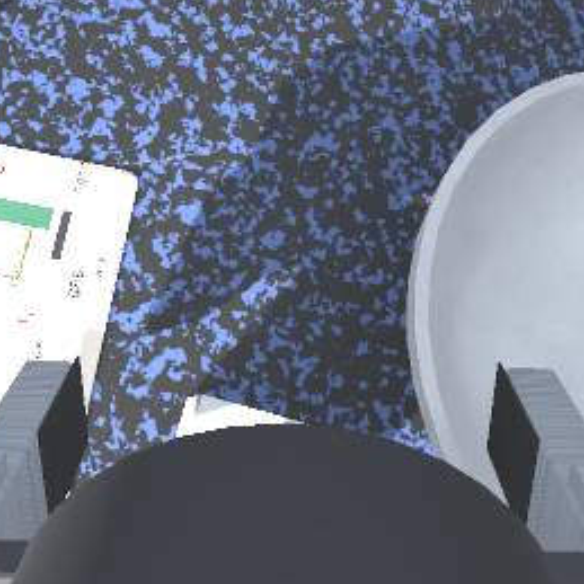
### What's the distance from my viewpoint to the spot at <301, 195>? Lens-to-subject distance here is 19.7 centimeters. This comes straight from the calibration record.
19.7 centimeters

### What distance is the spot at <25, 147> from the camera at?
18 centimeters

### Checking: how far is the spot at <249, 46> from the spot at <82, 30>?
4.9 centimeters

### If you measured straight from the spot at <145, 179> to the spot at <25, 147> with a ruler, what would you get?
3.3 centimeters

